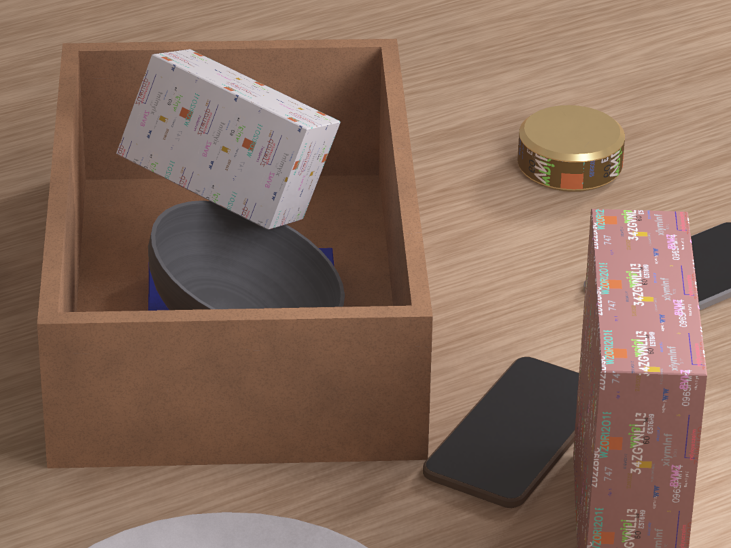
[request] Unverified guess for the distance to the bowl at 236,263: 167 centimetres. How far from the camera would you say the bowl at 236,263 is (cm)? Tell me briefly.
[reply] Approximately 190 centimetres.
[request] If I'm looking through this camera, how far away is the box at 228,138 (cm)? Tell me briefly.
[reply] Around 187 centimetres.
